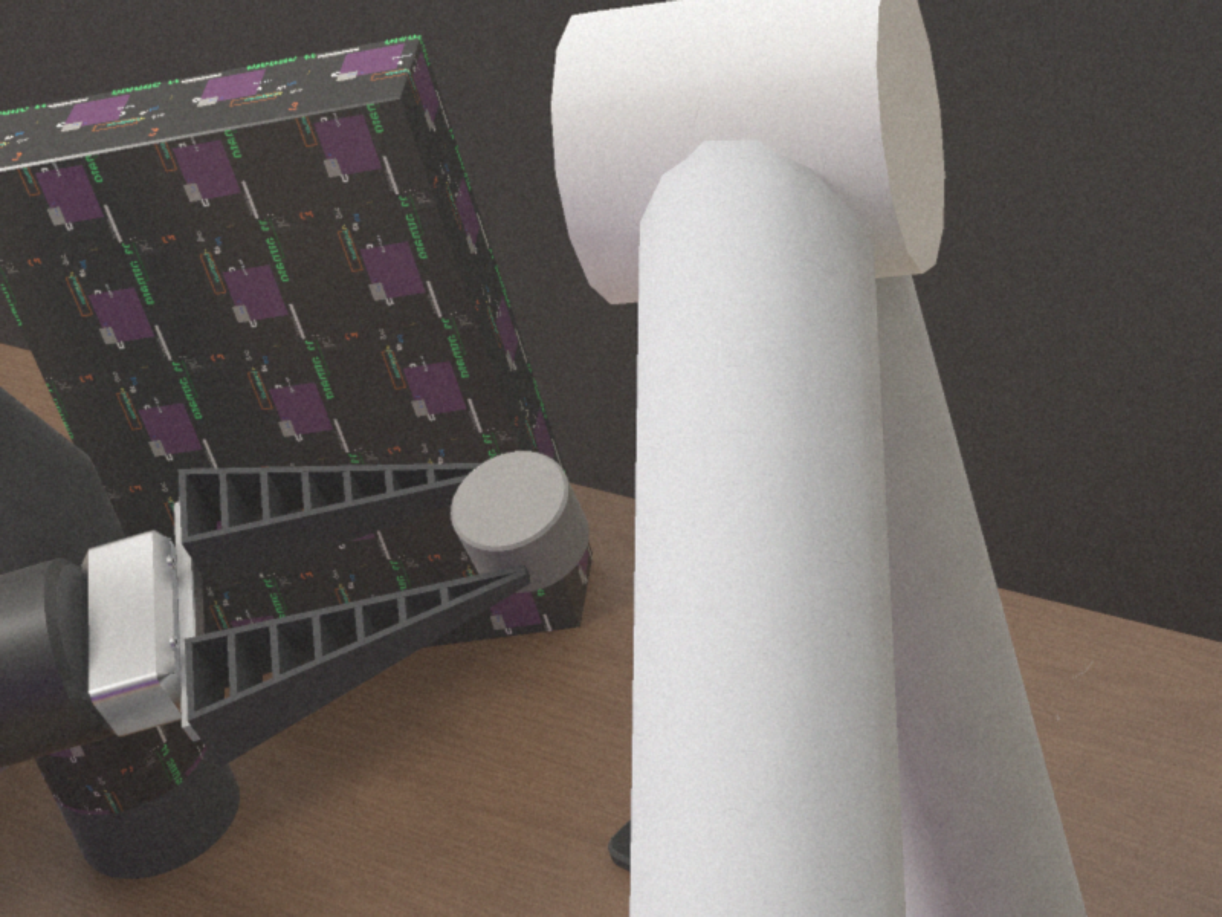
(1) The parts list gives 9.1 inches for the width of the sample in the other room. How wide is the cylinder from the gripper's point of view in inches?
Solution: Roughly 1.5 inches
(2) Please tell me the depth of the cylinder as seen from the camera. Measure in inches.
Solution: Roughly 35.4 inches
